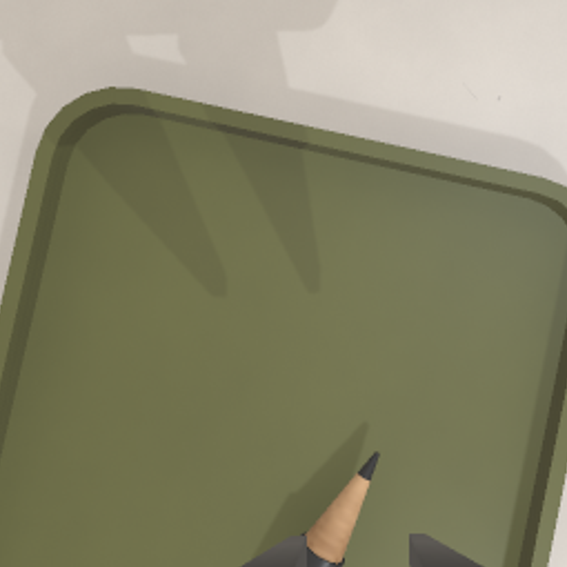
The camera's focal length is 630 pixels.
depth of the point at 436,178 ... 20.8 cm
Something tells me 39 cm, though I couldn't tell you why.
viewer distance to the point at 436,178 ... 20.8 cm
